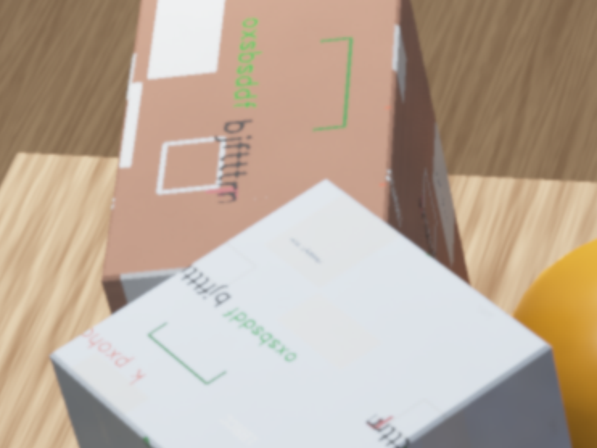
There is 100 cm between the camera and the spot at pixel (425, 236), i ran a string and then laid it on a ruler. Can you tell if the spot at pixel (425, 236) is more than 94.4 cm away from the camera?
yep
